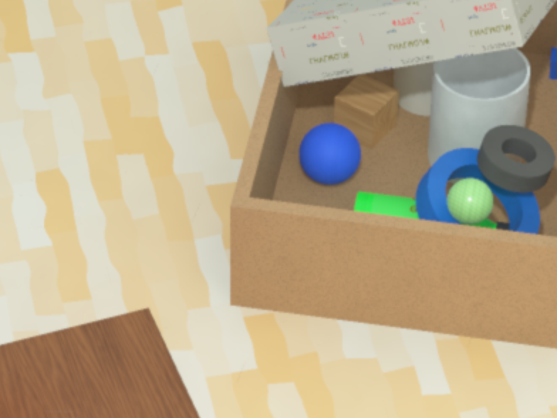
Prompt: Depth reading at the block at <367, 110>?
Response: 265 centimetres

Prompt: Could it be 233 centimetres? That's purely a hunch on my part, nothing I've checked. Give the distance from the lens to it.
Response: 265 centimetres

